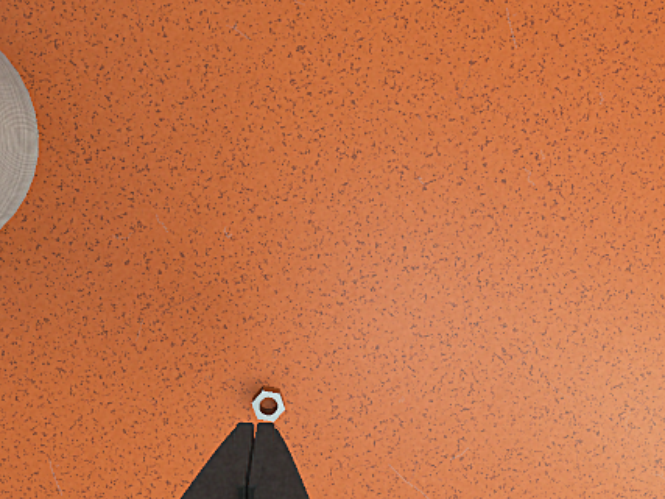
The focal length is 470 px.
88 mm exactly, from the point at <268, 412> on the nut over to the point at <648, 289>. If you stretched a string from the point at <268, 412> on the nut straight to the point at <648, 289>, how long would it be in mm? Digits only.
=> 88
